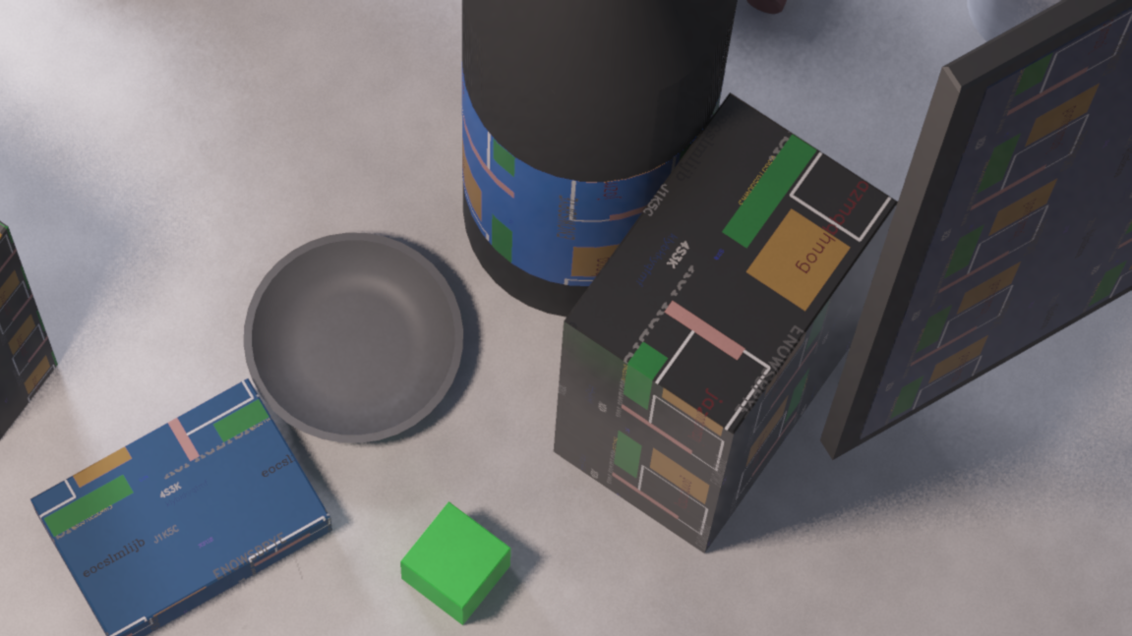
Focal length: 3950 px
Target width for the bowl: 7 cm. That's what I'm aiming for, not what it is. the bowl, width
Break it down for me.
Distance from the camera ≈ 143.9 cm
Opposite edges: (244, 338), (462, 338)
Size in the image = 462 − 244 = 218 px
True size = distance from the camera × size in the image / focal length = 143.9 × 218 / 3950 = 7.9 cm
